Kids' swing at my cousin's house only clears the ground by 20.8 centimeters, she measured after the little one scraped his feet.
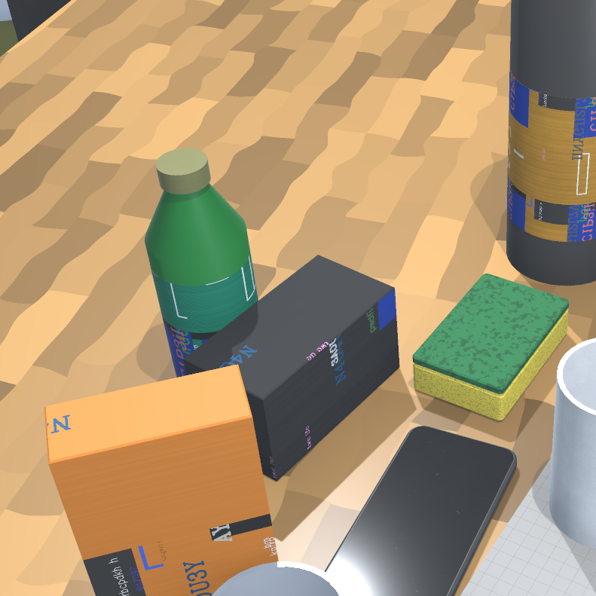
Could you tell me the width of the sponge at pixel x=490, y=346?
7.2 centimeters
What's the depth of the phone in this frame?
65.4 centimeters
